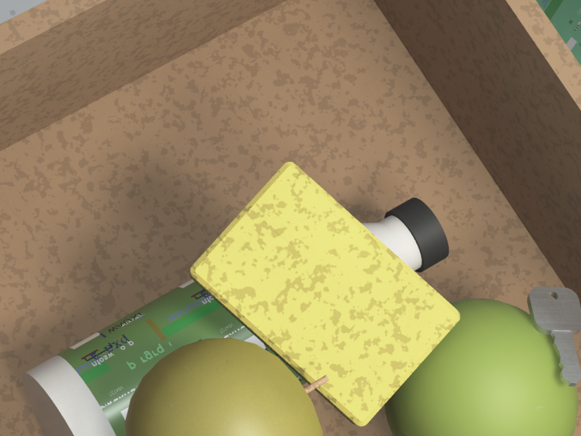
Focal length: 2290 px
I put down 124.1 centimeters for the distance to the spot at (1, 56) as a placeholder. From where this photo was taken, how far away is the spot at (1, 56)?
90.1 centimeters.

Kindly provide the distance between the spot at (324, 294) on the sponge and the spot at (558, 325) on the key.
10.3 centimeters.

